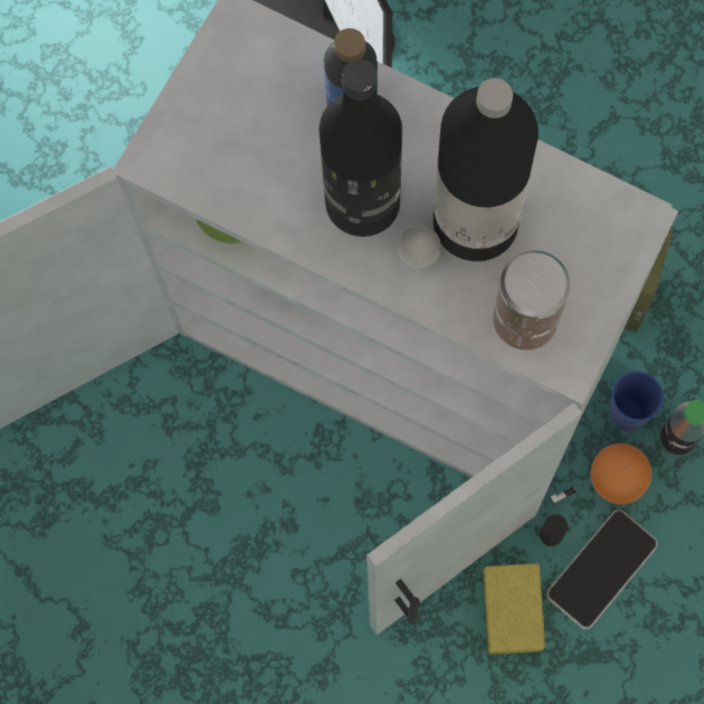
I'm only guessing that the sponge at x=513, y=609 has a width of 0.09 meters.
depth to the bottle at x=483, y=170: 1.54 meters
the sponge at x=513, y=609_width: 0.07 meters
